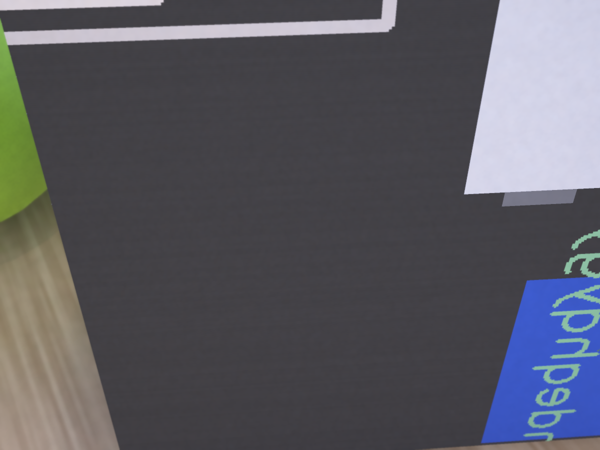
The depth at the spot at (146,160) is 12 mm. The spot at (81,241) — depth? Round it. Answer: 12 centimeters.
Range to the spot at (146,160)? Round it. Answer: I think there's been a mix-up: it looks like 12 centimeters, not 12 mm.
